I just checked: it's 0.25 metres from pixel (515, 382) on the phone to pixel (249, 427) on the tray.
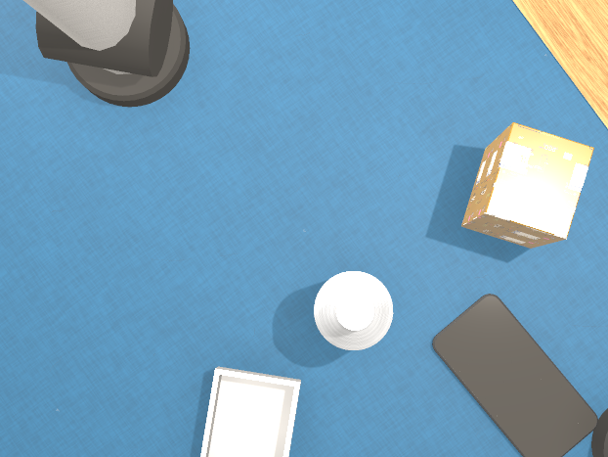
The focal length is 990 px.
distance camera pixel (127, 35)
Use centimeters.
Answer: 80.5
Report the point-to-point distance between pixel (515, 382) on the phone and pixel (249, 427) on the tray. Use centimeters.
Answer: 25
